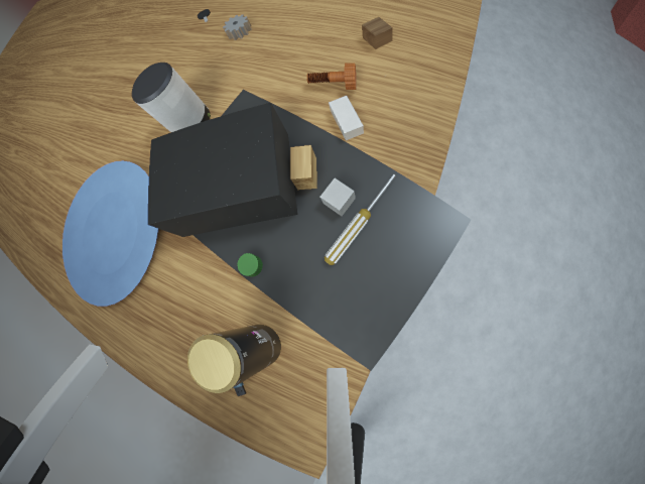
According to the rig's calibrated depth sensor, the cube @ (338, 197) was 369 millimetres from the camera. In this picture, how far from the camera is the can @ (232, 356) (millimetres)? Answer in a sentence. The camera is 251 millimetres from the can @ (232, 356).
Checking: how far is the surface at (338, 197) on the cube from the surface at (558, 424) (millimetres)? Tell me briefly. 1356 millimetres
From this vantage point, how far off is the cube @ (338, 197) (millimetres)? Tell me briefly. Based on your figure, 369 millimetres.
